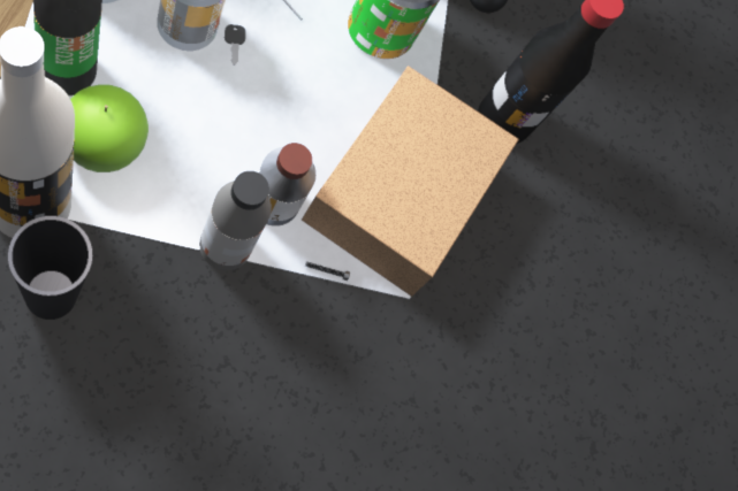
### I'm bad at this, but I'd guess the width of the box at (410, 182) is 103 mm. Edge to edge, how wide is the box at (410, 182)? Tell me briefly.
The true width of the box at (410, 182) is 128 mm.

